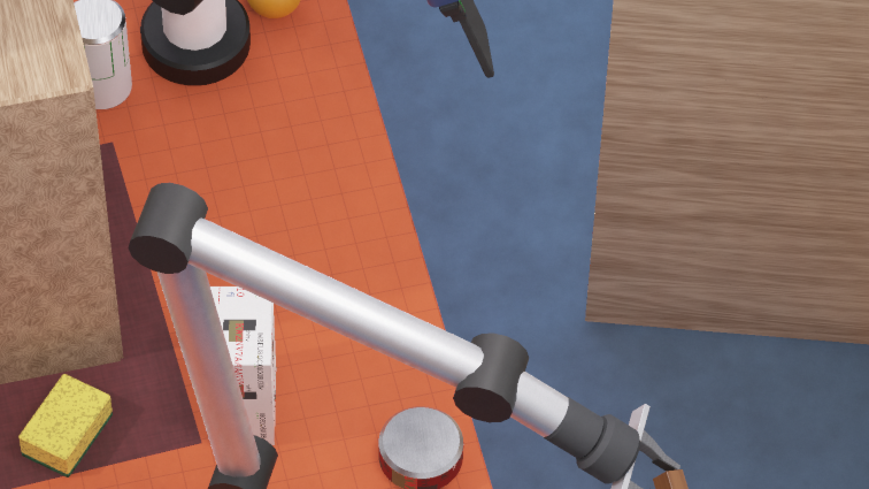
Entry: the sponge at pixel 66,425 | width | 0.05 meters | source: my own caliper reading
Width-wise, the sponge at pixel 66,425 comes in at 0.05 meters.
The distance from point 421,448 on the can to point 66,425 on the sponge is 0.28 meters.
